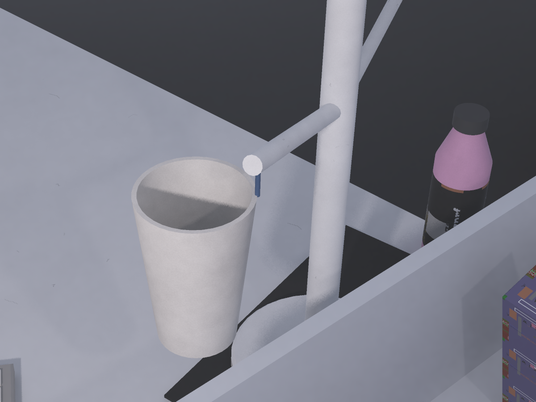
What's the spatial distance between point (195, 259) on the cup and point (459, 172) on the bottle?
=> About 37 cm apart.
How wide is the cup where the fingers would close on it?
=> About 6 cm.
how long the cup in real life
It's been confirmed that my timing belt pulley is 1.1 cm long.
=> Approximately 13 cm.
